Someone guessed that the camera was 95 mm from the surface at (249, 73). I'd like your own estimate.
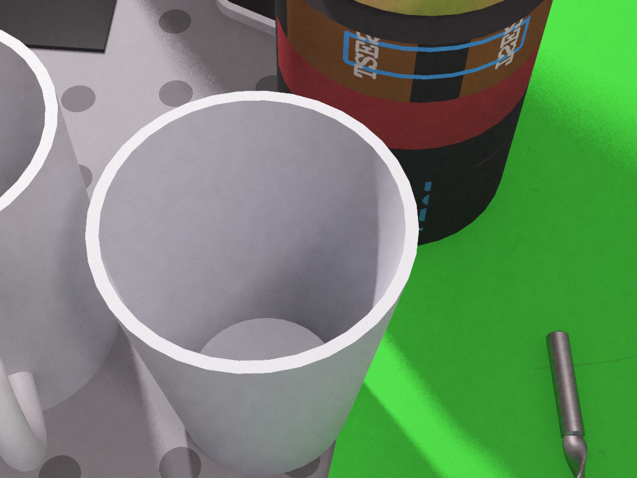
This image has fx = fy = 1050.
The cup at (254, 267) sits 318 mm from the camera.
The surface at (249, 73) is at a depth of 402 mm.
